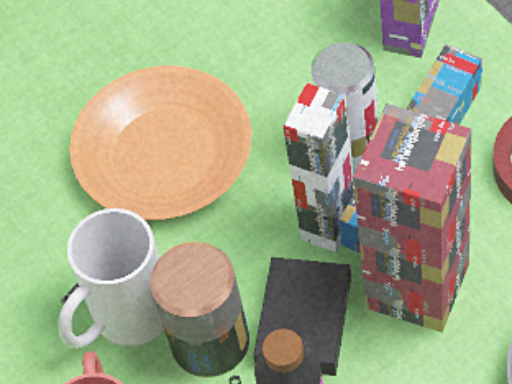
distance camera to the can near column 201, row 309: 4.3 ft
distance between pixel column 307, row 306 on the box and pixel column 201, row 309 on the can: 0.4 ft
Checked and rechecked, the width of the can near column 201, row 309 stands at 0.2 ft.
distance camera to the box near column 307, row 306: 4.4 ft
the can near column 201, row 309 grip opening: 0.2 ft
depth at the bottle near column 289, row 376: 4 ft
